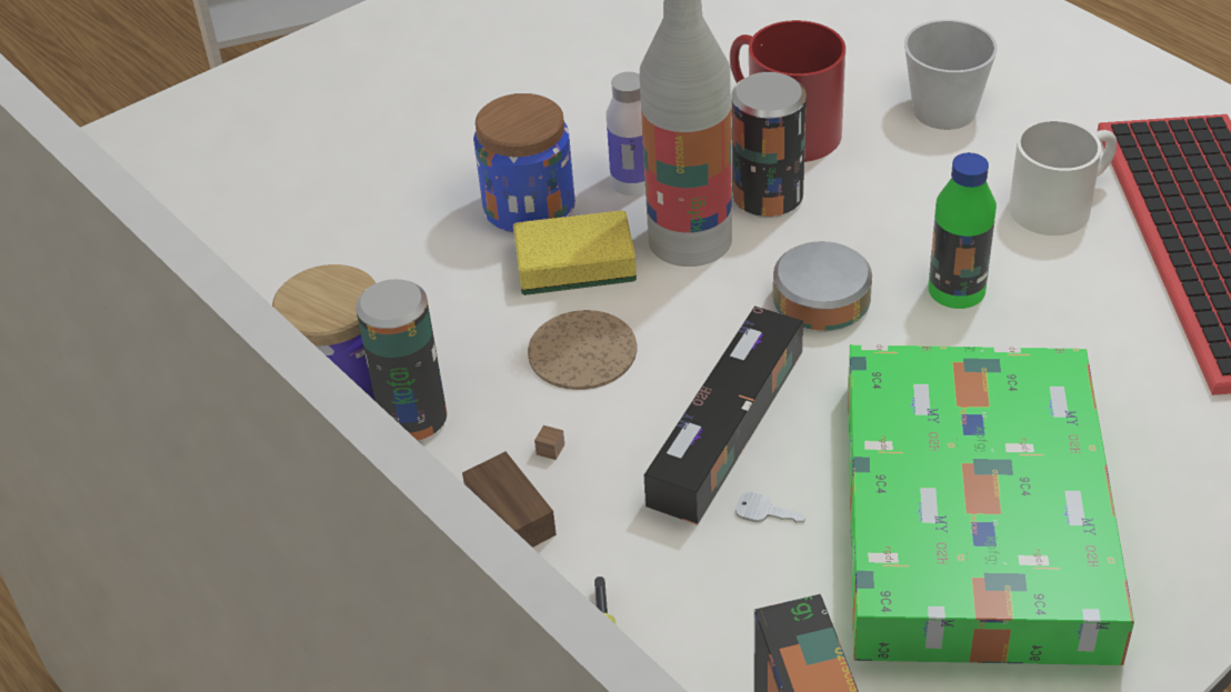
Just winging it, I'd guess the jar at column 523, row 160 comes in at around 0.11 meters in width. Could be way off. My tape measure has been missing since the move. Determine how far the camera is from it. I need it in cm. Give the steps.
Actual size: about 8.2 cm
Endpoints: (477, 168), (570, 155)
Size in the image = sqrt((570 - 477)^2 + (168 - 155)^2) = 94 px
Focal length: about 1690 px
Depth = focal length * actual size / size in the image = 1690 * 8.2 / 94 = 147.4 cm
